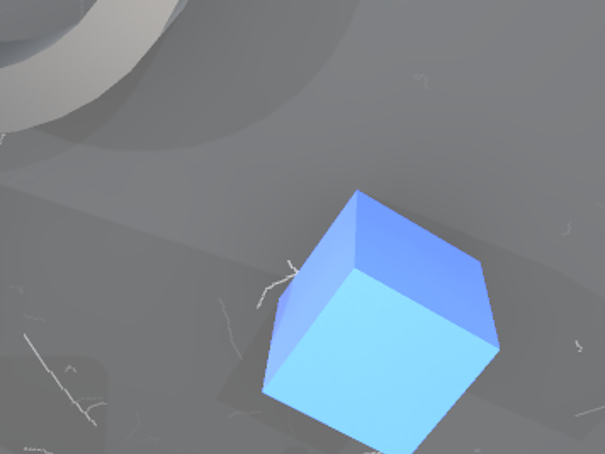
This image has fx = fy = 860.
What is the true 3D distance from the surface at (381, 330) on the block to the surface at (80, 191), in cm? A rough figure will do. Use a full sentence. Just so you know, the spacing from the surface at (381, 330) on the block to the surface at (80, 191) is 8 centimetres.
In the real scene, the surface at (381, 330) on the block and the surface at (80, 191) are separated by 8 centimetres, point to point.
